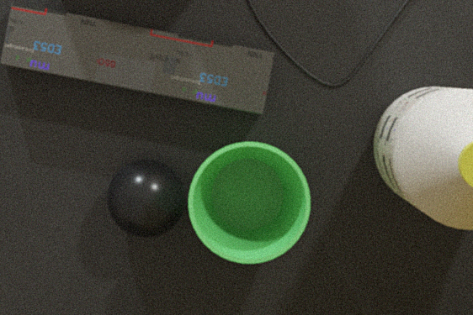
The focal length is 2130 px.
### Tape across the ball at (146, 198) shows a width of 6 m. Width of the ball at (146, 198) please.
It looks closer to 6cm, so I'd double-check that 6 m.

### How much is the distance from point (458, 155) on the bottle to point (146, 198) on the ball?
31cm

